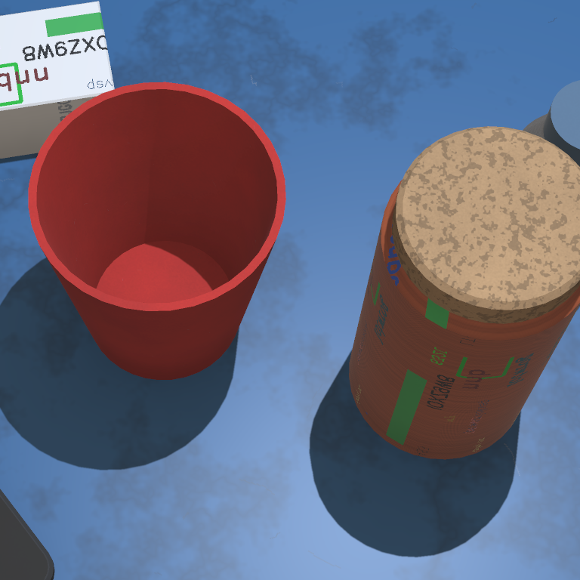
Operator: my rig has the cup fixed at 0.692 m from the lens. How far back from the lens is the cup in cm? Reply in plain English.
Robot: The distance from the camera to the cup is 69.2 cm.
